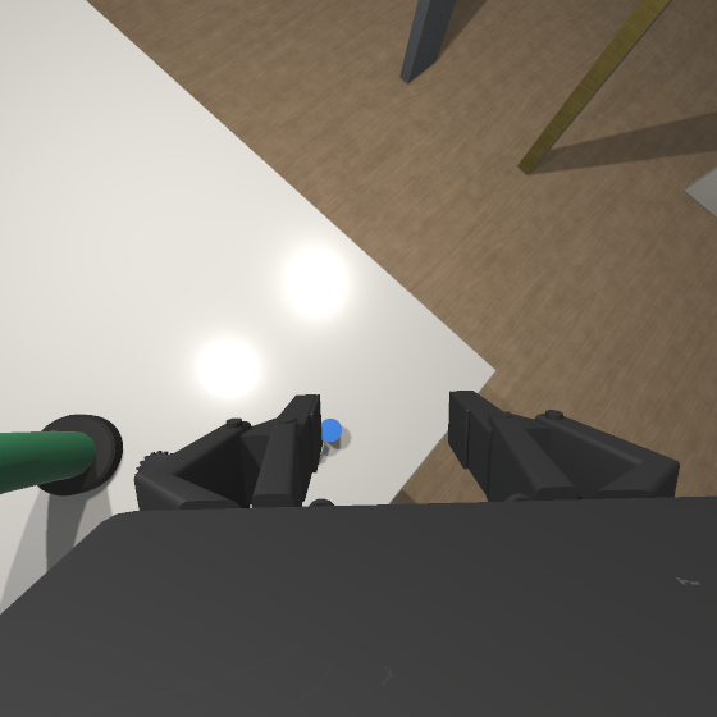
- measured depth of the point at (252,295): 18.7 in
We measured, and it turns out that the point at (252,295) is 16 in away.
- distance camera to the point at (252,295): 16 in
